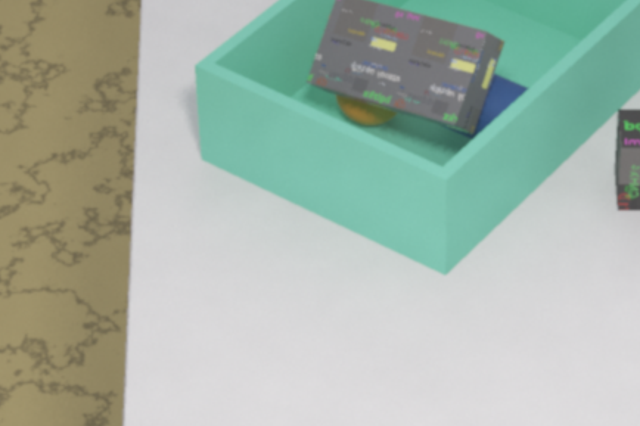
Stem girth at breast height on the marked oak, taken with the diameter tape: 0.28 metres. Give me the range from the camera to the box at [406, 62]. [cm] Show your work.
Real size: about 9.7 cm
Edges: (391, 109), (419, 14)
Size in the image = sqrt((419 - 391)^2 + (109 - 14)^2) = 99 px
Focal length: about 2590 px
Depth = focal length * real size / size in the image = 2590 * 9.7 / 99 = 253.8 cm
